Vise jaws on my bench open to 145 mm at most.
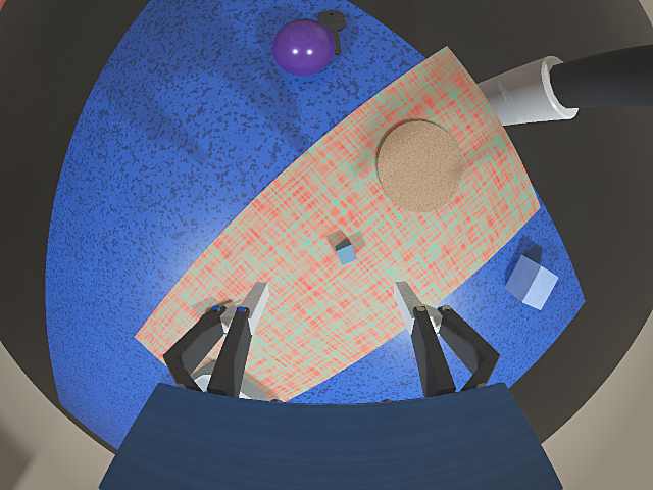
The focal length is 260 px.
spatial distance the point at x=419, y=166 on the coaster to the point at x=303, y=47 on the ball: 158 mm
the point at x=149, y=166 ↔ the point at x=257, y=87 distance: 152 mm
